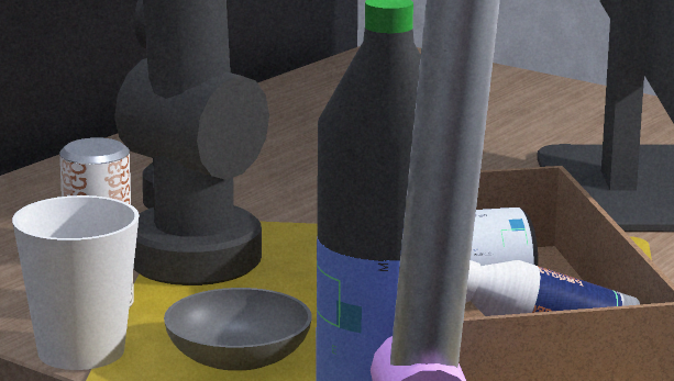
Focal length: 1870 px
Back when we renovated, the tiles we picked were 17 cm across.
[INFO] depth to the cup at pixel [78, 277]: 134 cm
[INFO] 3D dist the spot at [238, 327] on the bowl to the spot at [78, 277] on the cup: 15 cm
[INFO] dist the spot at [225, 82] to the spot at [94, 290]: 23 cm
